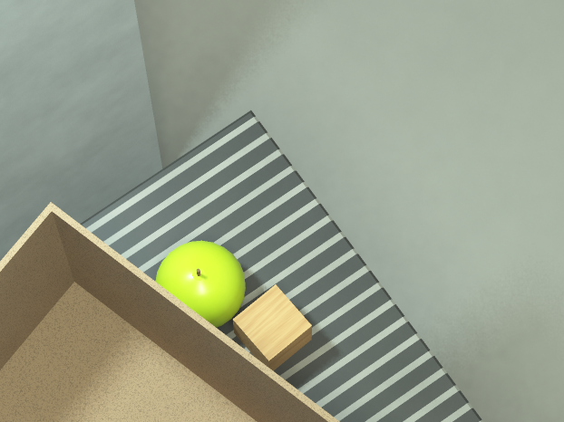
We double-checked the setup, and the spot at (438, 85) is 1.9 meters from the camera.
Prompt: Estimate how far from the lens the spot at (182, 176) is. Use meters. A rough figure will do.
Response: 1.4 meters.

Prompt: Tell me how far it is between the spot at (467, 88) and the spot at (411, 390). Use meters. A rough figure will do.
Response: 0.6 meters.

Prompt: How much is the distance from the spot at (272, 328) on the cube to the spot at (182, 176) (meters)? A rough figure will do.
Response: 0.1 meters.

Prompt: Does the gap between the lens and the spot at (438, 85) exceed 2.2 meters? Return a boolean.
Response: False

